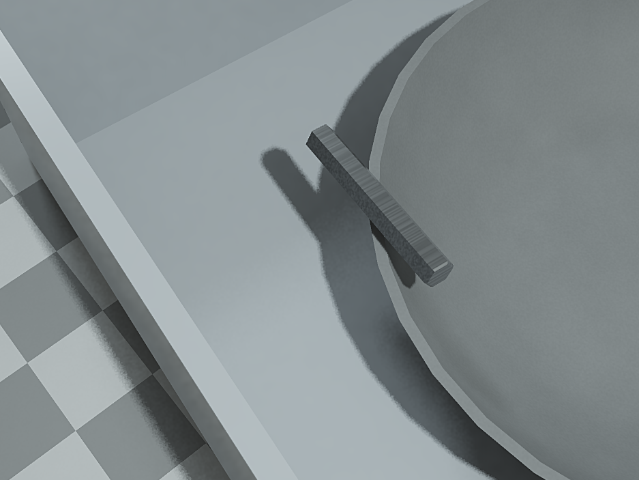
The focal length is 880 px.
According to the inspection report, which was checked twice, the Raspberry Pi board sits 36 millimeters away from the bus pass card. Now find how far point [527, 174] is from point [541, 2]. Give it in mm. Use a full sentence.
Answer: The Euclidean distance from point [541, 2] to point [527, 174] measures 54 millimeters.
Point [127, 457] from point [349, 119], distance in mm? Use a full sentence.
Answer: A string stretched from point [127, 457] to point [349, 119] would measure 131 millimeters.
